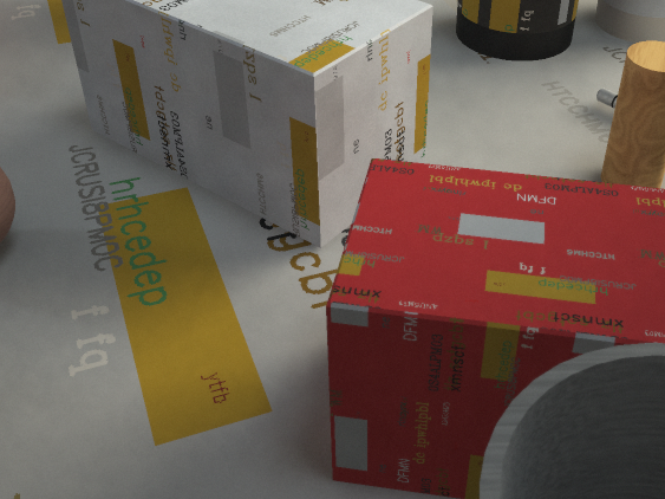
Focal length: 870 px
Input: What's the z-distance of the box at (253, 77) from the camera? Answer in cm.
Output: Somewhere near 29.7 centimeters.
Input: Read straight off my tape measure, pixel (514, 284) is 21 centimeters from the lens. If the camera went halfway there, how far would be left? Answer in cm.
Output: It works out to 10.5 centimeters.
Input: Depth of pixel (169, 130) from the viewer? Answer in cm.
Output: Depth: 35.6 centimeters.
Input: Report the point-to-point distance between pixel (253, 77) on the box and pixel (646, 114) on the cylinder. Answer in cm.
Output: Straight line: 15 centimeters.
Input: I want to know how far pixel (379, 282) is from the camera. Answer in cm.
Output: The camera is 21.2 centimeters from pixel (379, 282).
